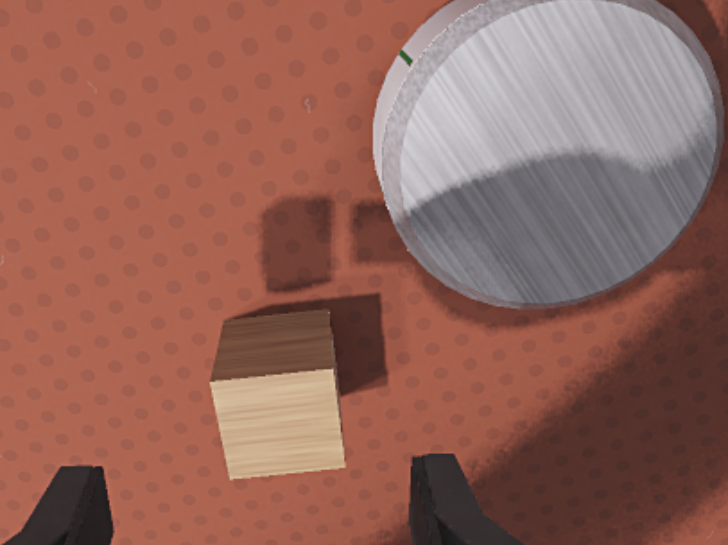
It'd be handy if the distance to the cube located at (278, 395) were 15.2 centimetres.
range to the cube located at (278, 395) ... 19.3 centimetres
